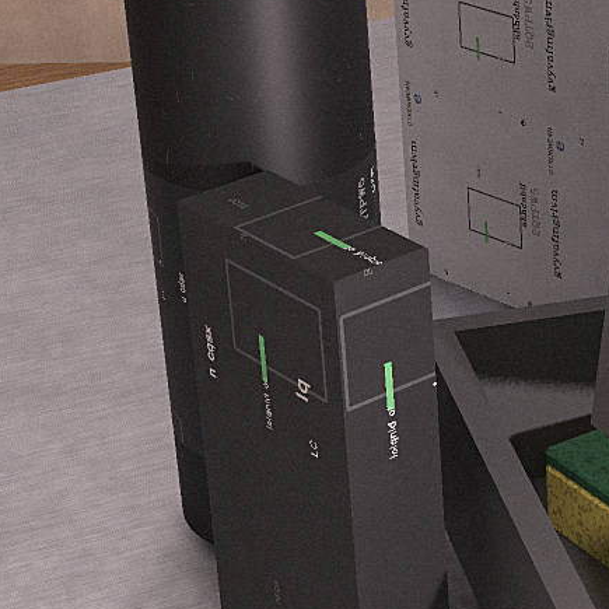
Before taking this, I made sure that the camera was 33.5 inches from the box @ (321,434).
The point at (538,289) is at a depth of 45.3 inches.
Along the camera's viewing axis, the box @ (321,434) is 33.5 inches out.
